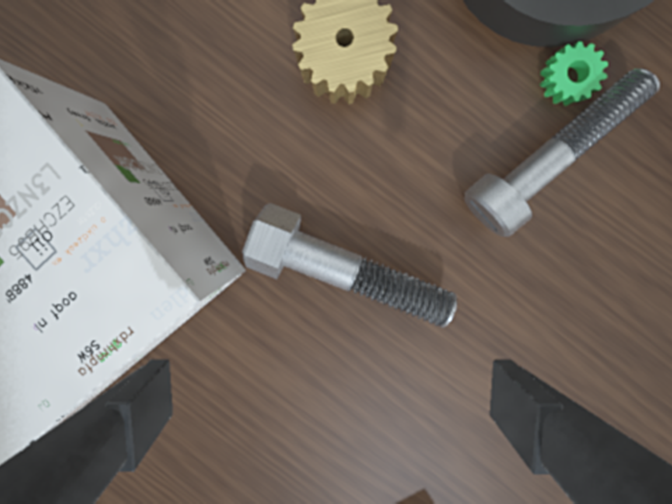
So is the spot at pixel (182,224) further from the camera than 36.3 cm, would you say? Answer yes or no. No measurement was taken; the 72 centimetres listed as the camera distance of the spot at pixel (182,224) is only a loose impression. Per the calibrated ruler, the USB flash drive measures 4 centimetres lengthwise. no
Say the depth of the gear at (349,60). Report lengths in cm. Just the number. 18.2
